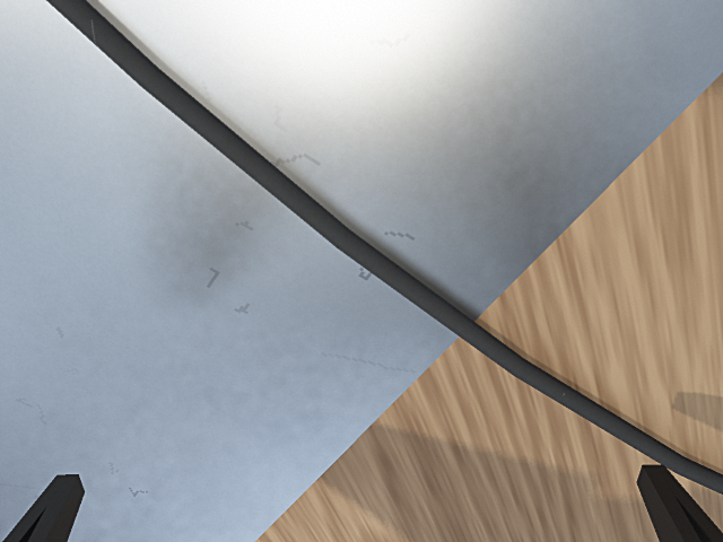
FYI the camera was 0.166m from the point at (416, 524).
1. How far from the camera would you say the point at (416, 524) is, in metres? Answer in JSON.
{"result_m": 0.166}
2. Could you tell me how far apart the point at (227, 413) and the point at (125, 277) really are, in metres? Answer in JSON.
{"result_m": 0.04}
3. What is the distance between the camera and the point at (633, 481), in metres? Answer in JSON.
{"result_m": 0.154}
